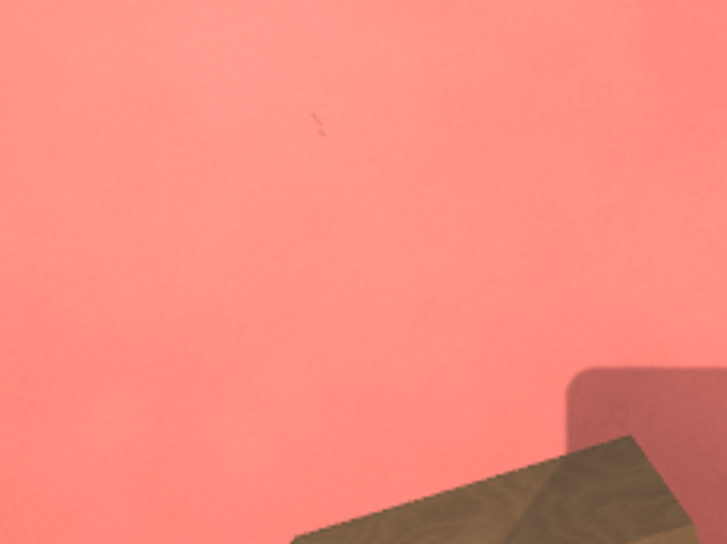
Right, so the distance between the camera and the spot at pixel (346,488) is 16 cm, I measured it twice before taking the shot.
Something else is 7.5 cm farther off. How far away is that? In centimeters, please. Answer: 23.5 cm
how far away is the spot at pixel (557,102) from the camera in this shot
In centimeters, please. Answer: 15.5 cm
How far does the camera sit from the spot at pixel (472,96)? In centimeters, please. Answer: 15.7 cm
